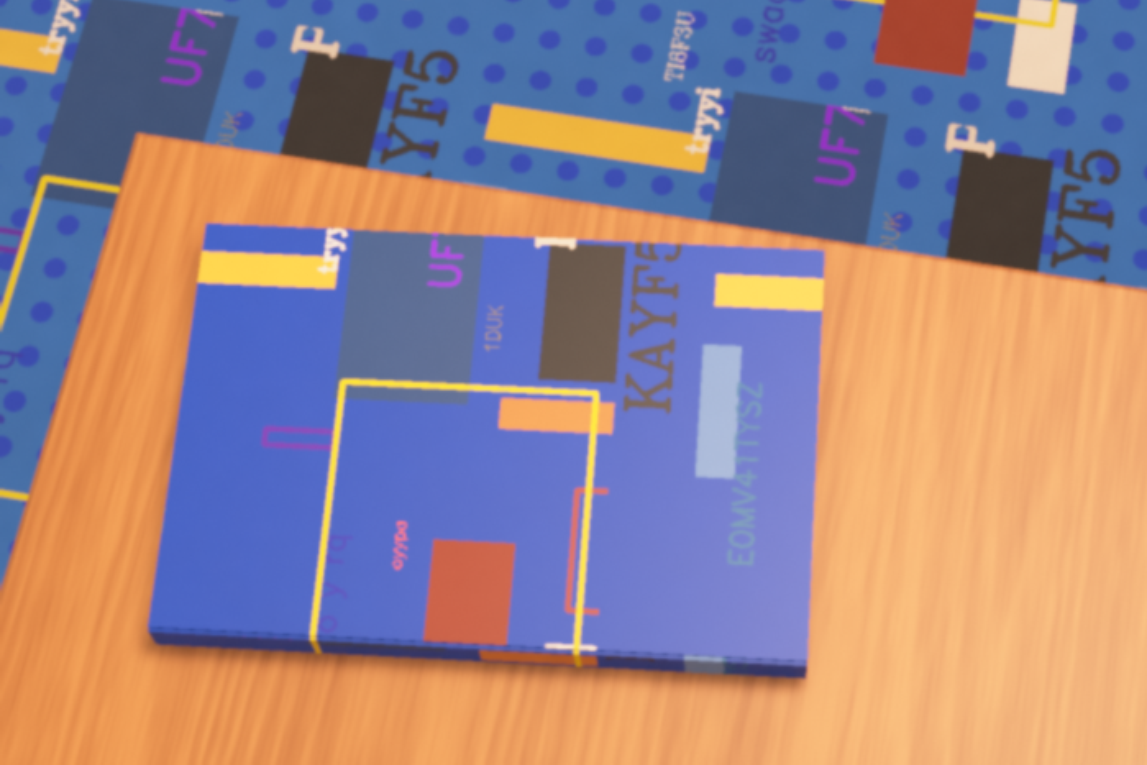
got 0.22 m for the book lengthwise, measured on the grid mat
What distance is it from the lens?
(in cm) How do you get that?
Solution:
True size = 22.0 cm (as stated)
Edge pixels: (177, 434), (814, 464)
Apparent size = √((814 - 177)² + (464 - 434)²) = 638 px
Focal length ≈ 2780 px
Distance from the camera = focal length × true size / apparent size = 2780 × 22.0 / 638 = 95.9 cm
